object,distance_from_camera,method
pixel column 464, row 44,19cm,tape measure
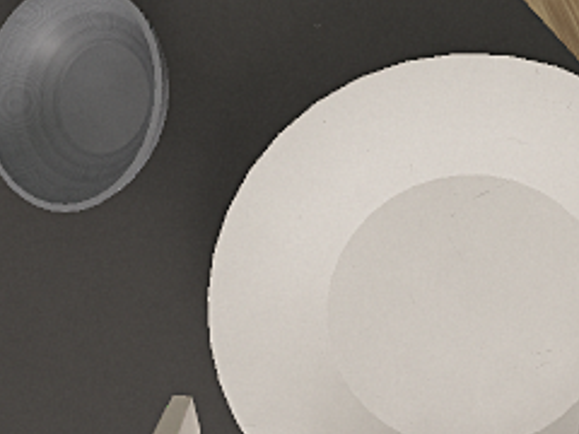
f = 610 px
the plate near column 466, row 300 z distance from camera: 20cm
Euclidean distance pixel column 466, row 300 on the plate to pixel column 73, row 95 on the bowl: 17cm
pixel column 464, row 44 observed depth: 19cm
